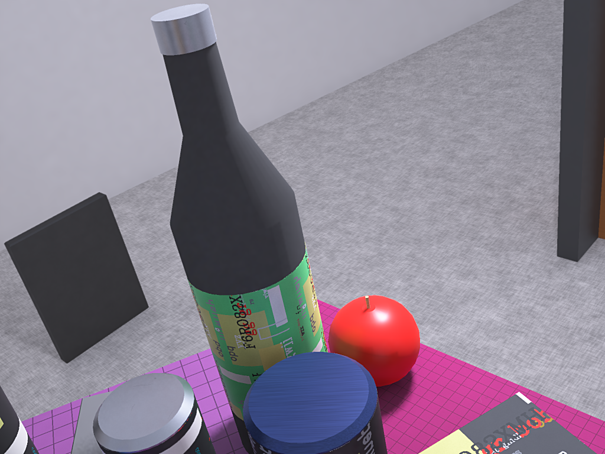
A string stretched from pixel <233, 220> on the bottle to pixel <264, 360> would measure 9.8cm.
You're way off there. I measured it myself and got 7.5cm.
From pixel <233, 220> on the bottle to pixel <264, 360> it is 7.5cm.
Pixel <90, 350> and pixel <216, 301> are 135.8cm apart.
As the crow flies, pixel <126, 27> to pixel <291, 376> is 203.2cm.
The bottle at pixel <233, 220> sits 27cm from the camera.
